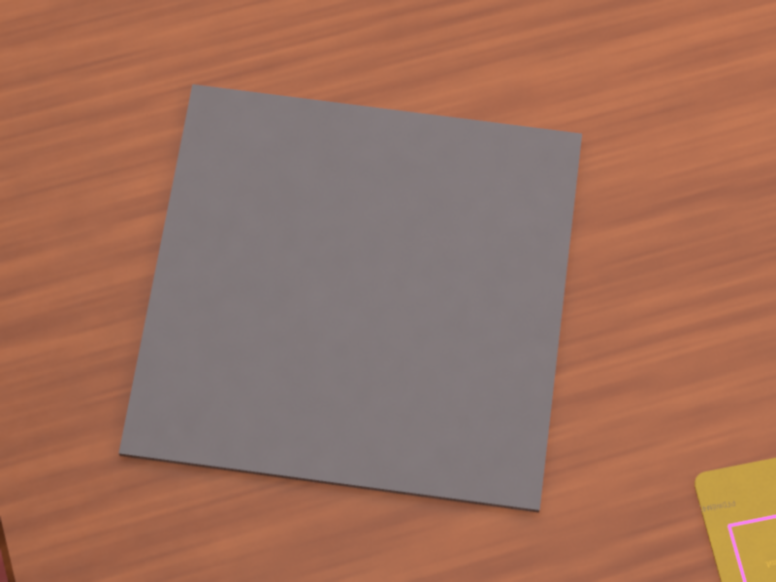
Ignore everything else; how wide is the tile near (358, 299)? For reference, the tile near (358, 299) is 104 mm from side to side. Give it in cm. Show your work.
Real size ~ 10.4 cm (as stated)
There's nothing to calculate: the width is 10.4 cm.
